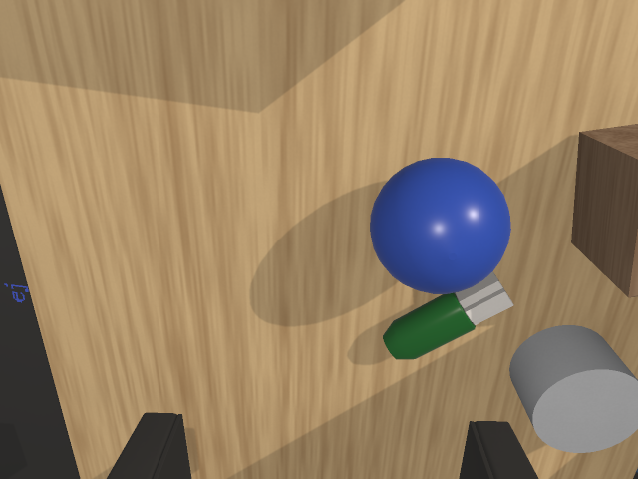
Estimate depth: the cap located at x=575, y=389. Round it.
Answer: About 0.16 m.
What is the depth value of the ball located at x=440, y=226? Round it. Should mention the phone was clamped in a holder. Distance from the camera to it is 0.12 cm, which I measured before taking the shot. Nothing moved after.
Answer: About 0.12 m, going by the photo. Is 0.12 cm a typo?
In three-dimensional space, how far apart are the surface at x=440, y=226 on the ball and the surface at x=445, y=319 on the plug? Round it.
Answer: About 0.05 m.
